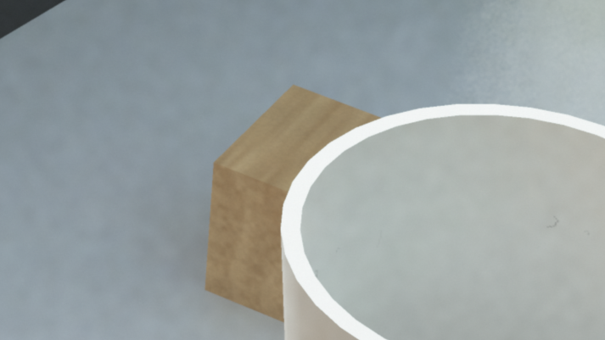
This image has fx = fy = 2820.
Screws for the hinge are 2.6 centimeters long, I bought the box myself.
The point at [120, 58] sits 67 centimeters from the camera.
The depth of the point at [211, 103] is 65.8 centimeters.
